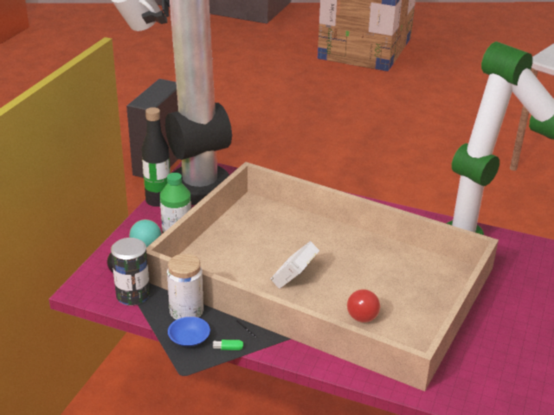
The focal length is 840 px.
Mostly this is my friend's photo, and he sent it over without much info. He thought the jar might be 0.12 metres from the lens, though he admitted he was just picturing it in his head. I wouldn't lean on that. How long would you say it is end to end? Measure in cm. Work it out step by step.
Depth ≈ 157.8 cm
Edges: (183, 254), (187, 315)
Apparent span = sqrt((187 - 183)^2 + (315 - 254)^2) = 61 px
Real span = depth * apparent span / focal length = 157.8 * 61 / 840 = 11.5 cm
